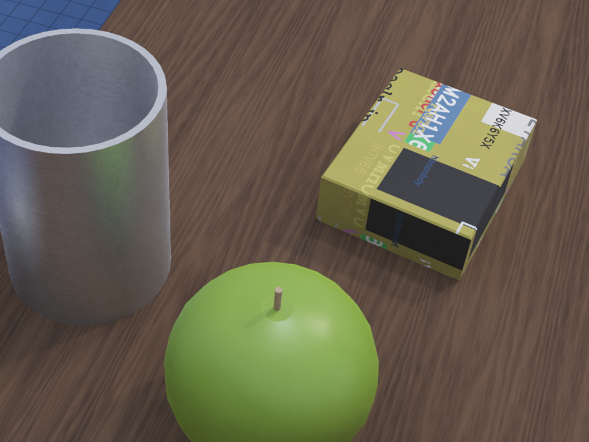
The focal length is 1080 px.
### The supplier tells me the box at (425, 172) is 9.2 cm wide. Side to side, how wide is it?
9.2 cm.

